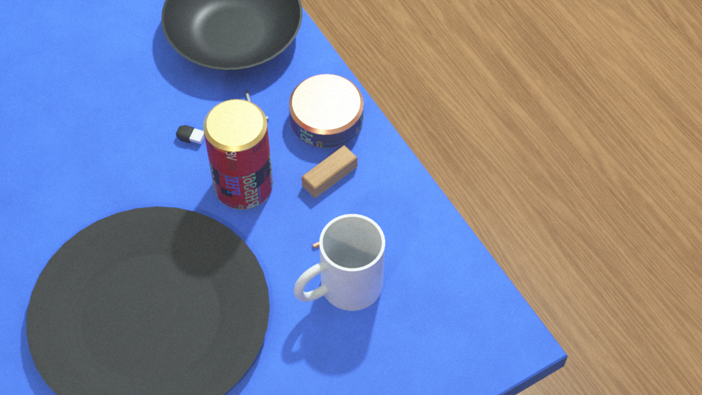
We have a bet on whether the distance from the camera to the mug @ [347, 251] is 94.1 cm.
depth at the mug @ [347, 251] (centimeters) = 126.1
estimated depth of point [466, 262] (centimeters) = 127.2
